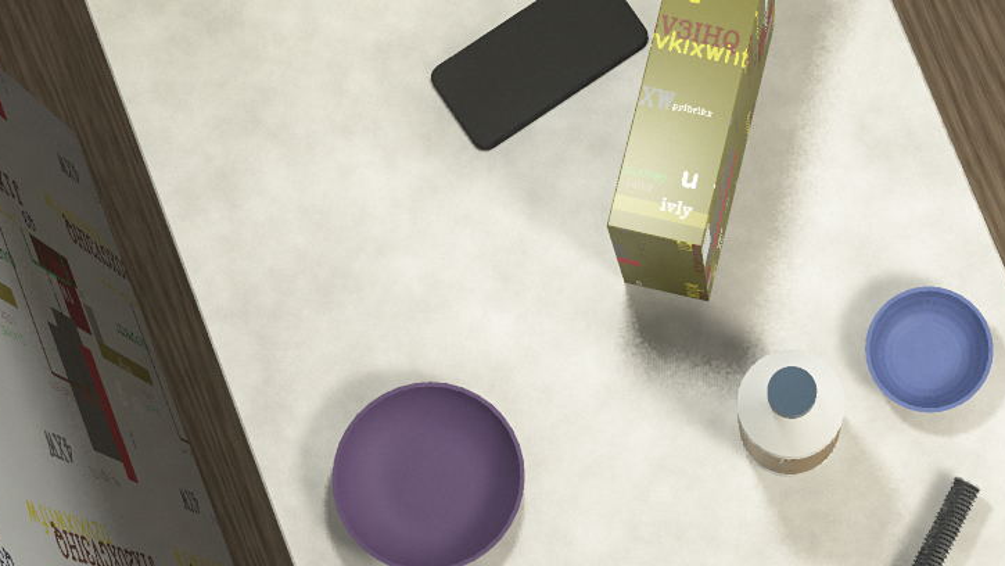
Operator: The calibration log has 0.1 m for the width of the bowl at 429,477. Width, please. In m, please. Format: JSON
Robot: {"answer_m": 0.1}
